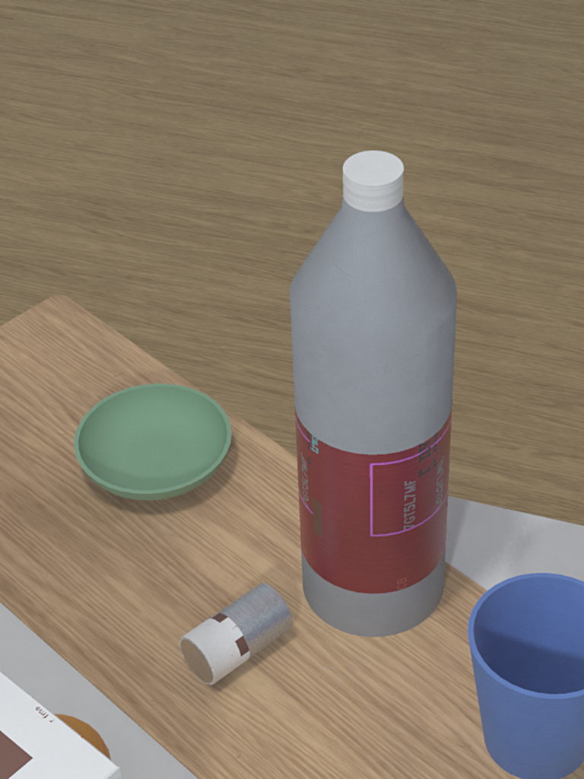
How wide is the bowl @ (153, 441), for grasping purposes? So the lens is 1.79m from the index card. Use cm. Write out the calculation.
Distance from the camera ≈ 108.7 cm
Edge pixels: (74, 441), (230, 441)
Size in pixels = 230 − 74 = 156 px
Focal length ≈ 1650 px
Actual size = distance from the camera × size in pixels ÷ focal length = 108.7 × 156 ÷ 1650 = 10.3 cm
